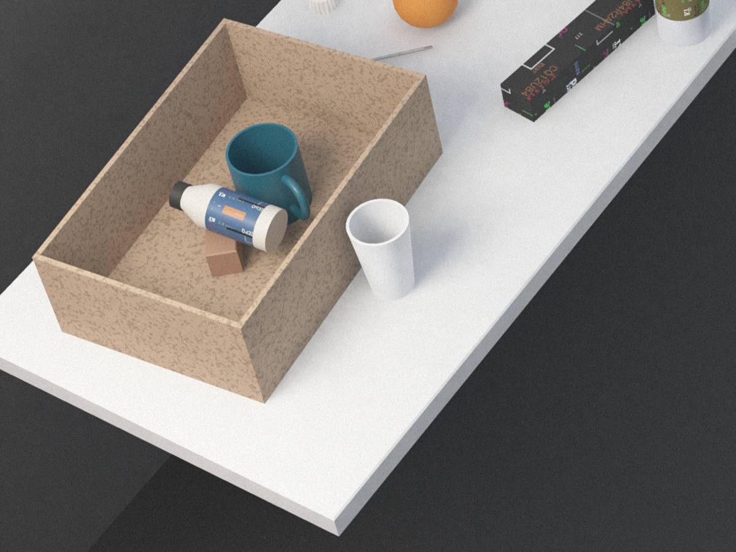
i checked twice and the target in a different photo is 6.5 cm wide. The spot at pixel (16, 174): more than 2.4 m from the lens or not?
Yes.
